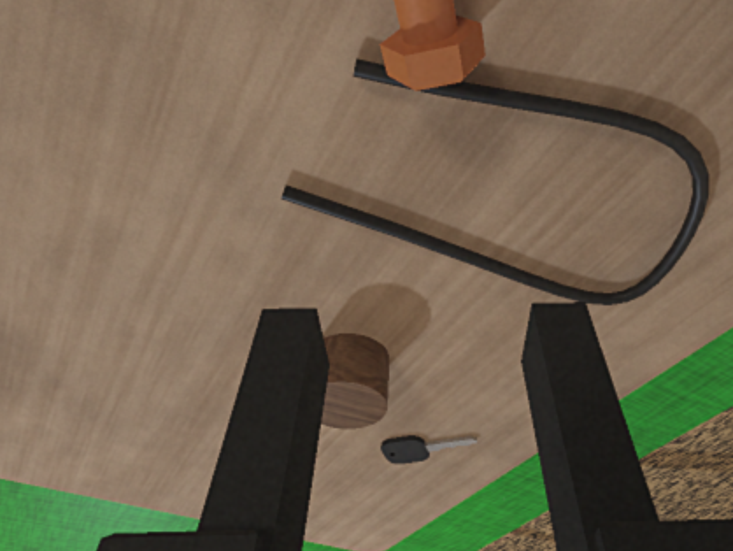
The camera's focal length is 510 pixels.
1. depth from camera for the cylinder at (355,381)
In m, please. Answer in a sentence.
The distance from the camera to the cylinder at (355,381) is 0.232 meters.
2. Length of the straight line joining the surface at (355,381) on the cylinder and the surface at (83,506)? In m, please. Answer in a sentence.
Measured in 3D, the distance from the surface at (355,381) on the cylinder to the surface at (83,506) is 0.286 meters.
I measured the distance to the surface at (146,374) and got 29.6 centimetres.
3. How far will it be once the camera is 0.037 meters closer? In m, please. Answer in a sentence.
It works out to 0.259 meters.
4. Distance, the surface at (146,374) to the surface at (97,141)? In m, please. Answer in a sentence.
The vector from the surface at (146,374) to the surface at (97,141) has a length of 0.145 meters.
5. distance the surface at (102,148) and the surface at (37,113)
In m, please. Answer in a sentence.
A string stretched from the surface at (102,148) to the surface at (37,113) would measure 0.022 meters.
